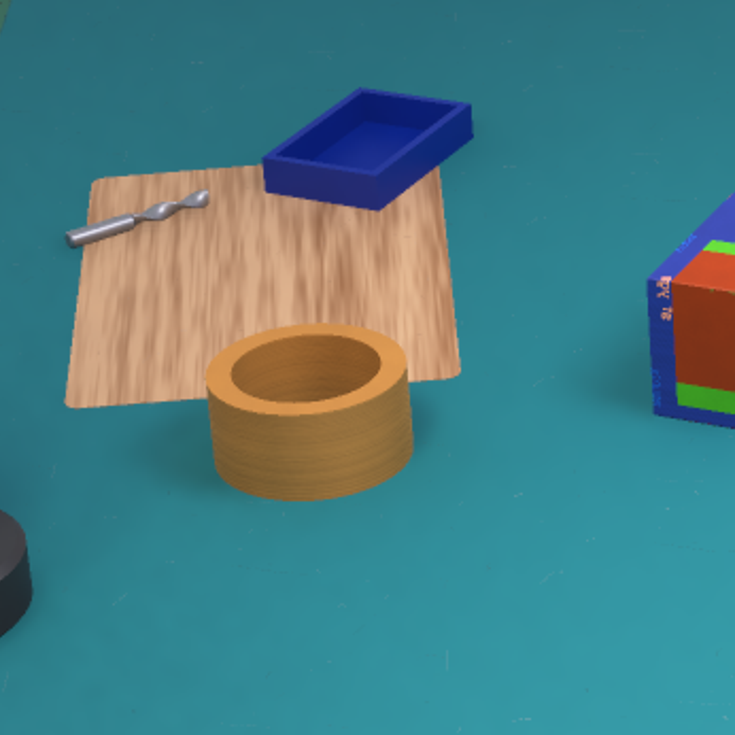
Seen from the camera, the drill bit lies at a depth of 2.05 meters.
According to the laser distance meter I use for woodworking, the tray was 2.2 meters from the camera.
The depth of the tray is 2.2 meters.
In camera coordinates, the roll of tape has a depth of 1.78 meters.
